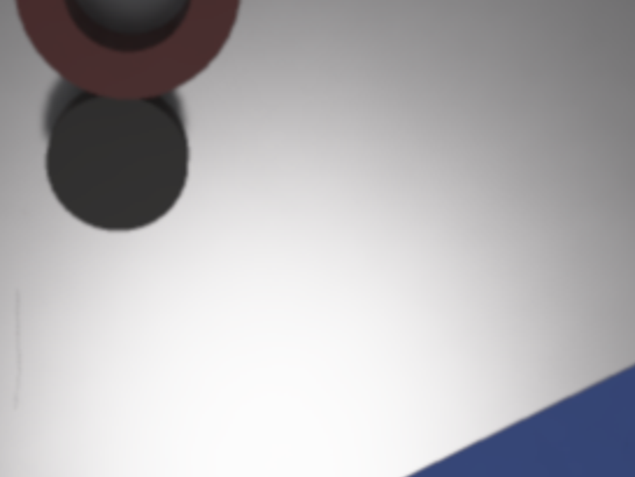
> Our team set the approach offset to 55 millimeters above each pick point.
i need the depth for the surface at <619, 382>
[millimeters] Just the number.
1470
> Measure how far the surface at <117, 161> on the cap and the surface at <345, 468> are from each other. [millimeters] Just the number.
123
